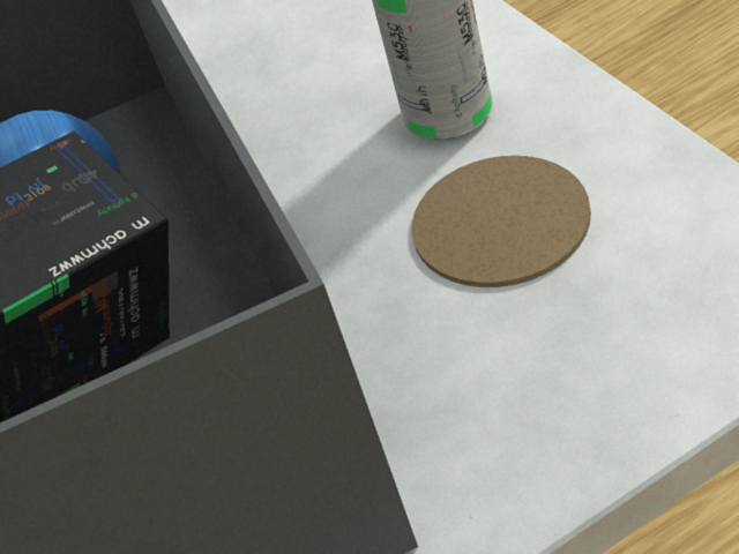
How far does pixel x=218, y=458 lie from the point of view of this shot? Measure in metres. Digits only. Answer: 0.484
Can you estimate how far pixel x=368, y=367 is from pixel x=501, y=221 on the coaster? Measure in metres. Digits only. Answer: 0.111
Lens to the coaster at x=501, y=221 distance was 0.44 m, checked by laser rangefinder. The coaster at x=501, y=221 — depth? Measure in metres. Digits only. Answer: 0.44
